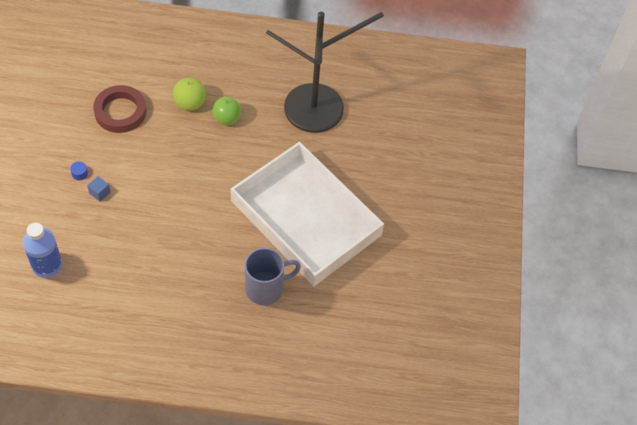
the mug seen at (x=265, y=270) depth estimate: 2.1 m
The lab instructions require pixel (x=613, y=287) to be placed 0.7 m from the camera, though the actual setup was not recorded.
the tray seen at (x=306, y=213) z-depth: 2.2 m
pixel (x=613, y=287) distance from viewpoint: 3.1 m
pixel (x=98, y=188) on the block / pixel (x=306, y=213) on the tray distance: 0.4 m
